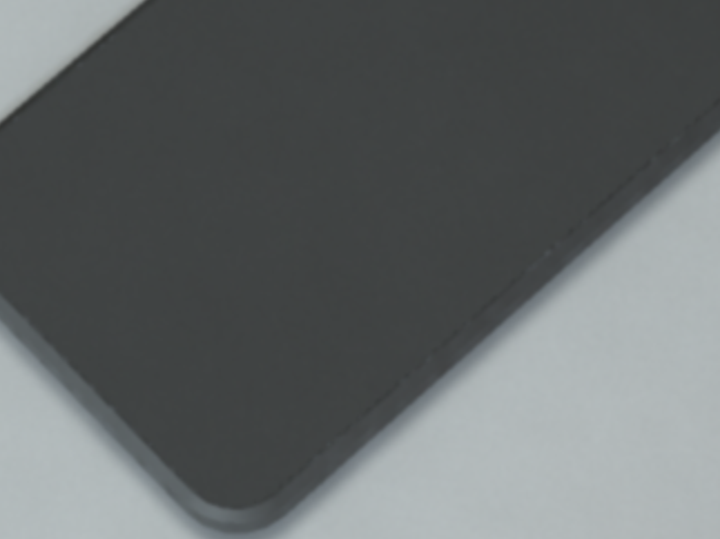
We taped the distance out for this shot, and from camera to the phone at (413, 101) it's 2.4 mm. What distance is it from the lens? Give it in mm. It looks closer to 726 mm, so I'd double-check that 2.4 mm.
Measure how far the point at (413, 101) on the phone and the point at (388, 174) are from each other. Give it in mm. 12 mm
